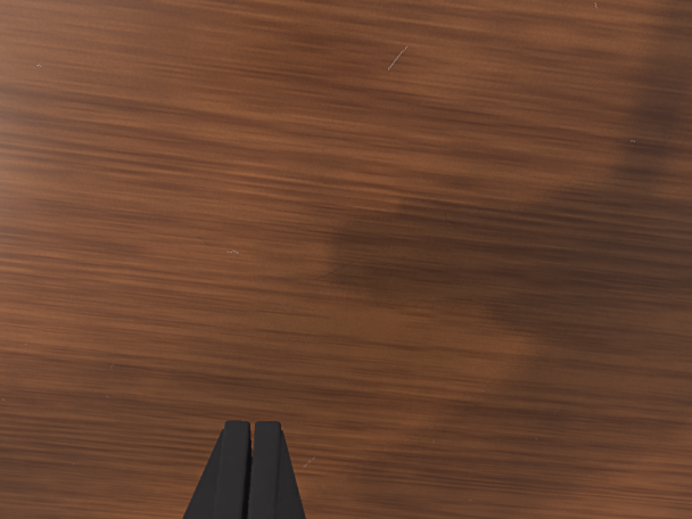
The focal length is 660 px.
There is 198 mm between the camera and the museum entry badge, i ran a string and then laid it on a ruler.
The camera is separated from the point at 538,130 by 223 mm.
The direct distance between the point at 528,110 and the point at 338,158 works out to 63 mm.
